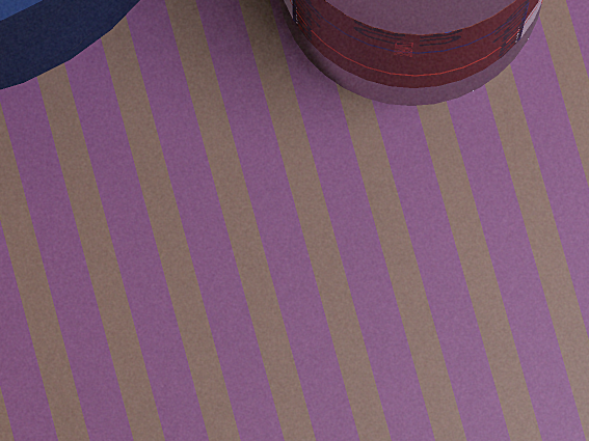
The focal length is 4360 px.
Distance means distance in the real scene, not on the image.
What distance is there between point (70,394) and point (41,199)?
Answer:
3.1 centimeters
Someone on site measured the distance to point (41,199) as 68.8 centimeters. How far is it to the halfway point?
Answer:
34.4 centimeters
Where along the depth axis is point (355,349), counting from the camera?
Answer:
68.4 centimeters
